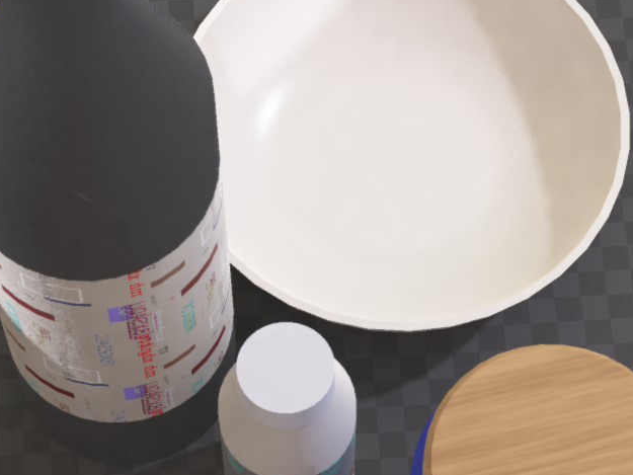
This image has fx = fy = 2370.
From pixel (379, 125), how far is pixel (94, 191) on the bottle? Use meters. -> 0.243 m.
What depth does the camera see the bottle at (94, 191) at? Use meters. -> 0.636 m.
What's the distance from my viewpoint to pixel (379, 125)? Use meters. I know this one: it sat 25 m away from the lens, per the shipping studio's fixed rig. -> I think there's been a mix-up: it looks like 0.863 m, not 25 m.
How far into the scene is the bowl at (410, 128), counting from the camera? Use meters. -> 0.863 m.
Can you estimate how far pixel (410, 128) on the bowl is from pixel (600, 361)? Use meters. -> 0.2 m.
